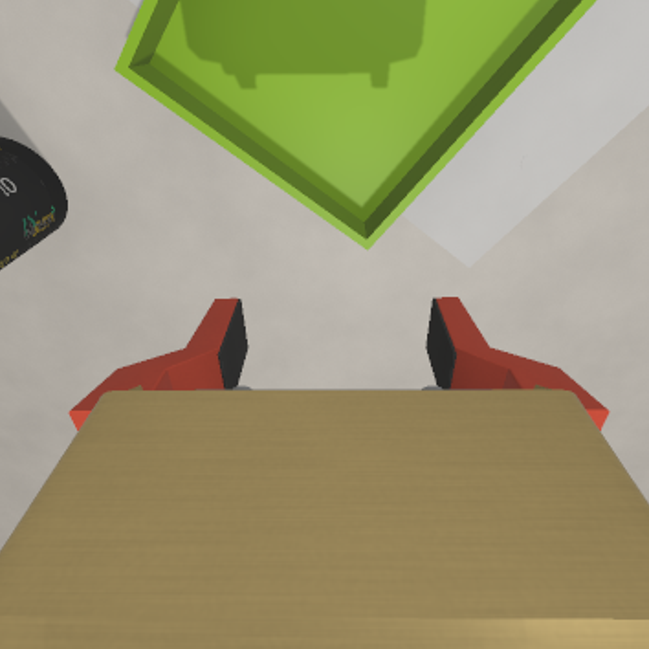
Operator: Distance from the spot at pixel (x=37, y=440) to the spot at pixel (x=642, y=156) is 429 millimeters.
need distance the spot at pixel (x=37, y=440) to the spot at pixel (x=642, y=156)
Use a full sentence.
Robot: The straight-line distance between the spot at pixel (x=37, y=440) and the spot at pixel (x=642, y=156) is 429 millimeters.
